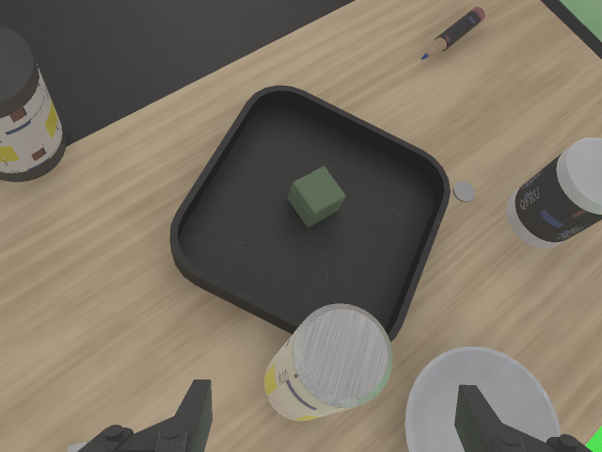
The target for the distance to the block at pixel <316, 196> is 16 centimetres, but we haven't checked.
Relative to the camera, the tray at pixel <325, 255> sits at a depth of 43.6 centimetres.
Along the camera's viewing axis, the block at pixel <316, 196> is 42 centimetres out.
